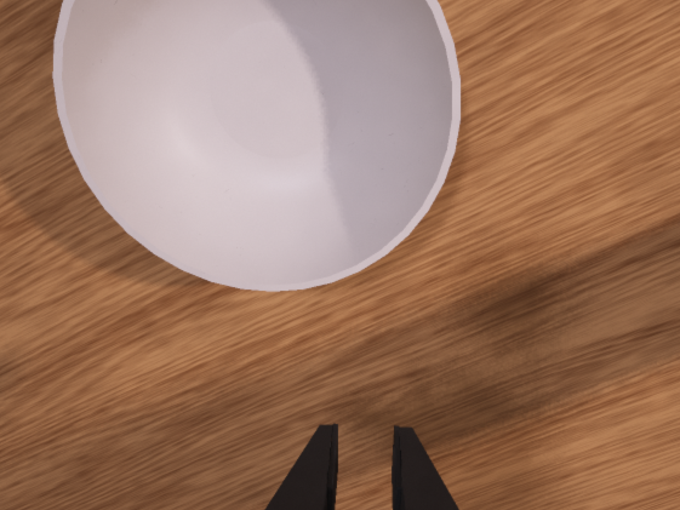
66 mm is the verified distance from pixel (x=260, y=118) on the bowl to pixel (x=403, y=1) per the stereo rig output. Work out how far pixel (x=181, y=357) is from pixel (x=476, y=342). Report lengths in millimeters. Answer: 131 mm
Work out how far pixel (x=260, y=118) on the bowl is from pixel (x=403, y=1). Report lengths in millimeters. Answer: 66 mm
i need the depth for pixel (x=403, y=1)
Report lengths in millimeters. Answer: 172 mm
